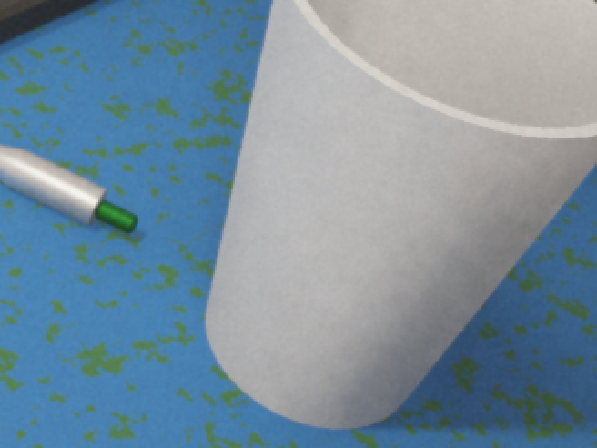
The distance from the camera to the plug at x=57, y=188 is 331 mm.
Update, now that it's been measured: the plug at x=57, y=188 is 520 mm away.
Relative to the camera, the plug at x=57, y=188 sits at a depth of 520 mm.
